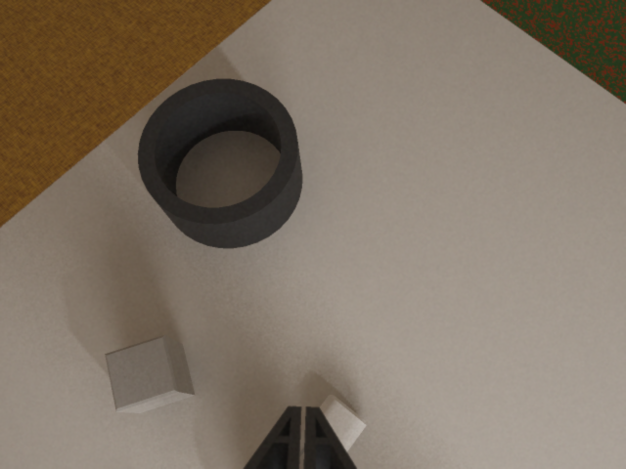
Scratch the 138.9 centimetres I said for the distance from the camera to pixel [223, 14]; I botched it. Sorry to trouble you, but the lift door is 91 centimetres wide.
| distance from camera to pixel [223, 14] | 124.1 centimetres. |
